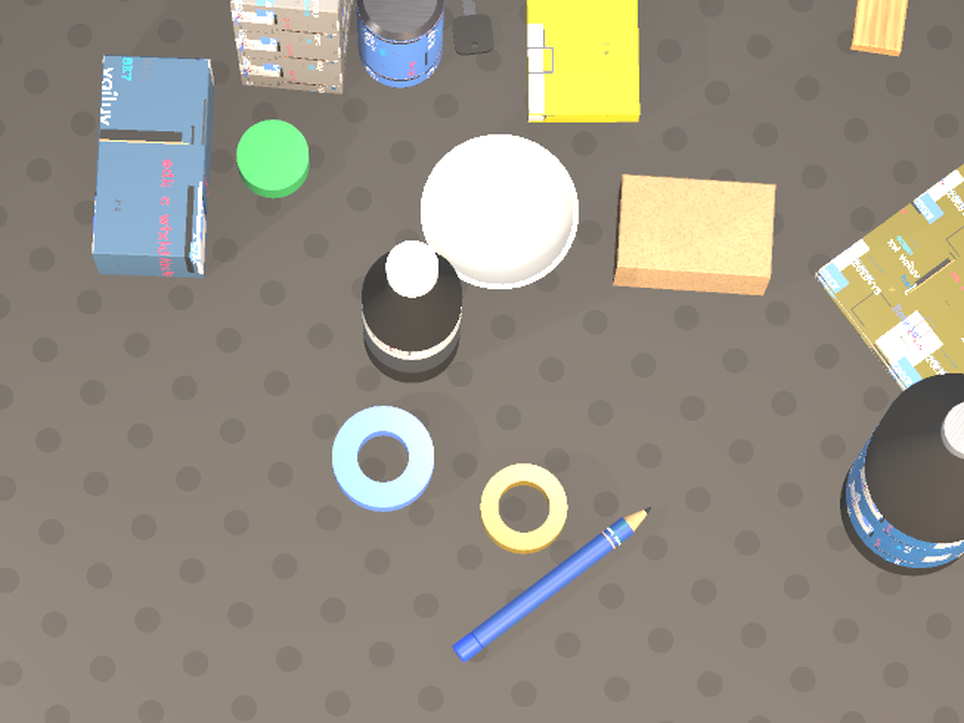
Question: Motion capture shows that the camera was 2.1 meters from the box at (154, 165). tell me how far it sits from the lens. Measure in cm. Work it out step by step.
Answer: Distance from the camera ≈ 210.0 cm (from the question)
No estimate is needed, so the answer is 210.0 cm.
